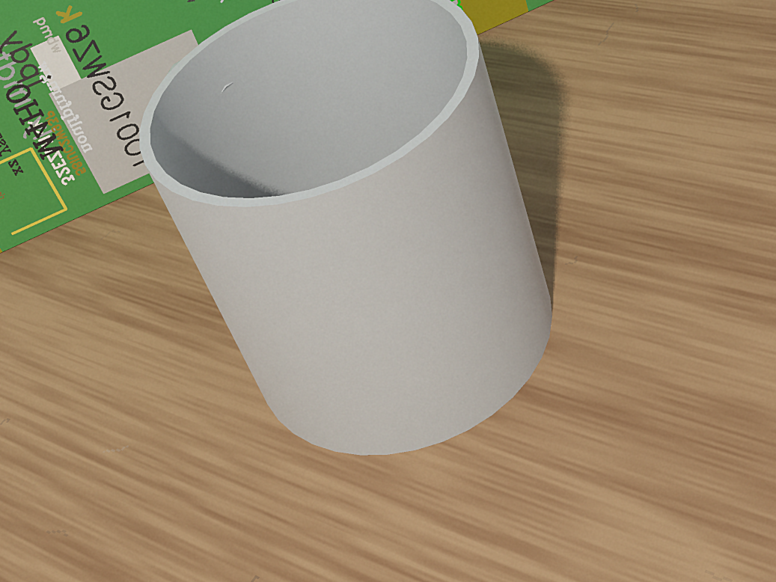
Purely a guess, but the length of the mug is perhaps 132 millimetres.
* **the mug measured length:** 131 millimetres
